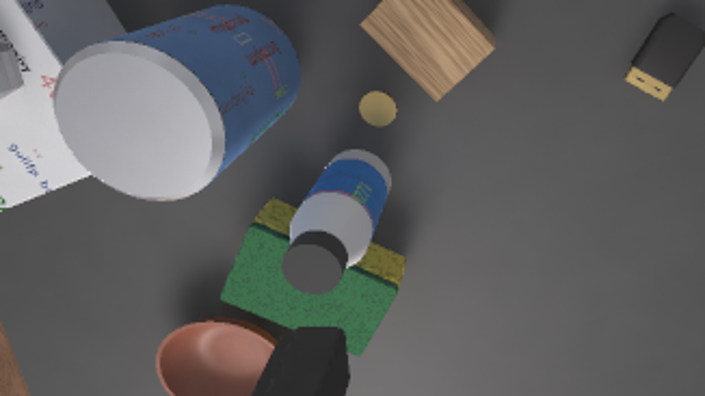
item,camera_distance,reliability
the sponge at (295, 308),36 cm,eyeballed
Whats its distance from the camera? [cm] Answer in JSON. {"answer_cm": 38.6}
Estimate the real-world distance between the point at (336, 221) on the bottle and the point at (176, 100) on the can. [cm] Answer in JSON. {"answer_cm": 9.5}
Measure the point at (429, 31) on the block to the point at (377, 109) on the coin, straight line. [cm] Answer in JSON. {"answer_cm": 7.2}
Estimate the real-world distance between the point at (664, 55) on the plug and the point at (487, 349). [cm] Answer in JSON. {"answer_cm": 25.3}
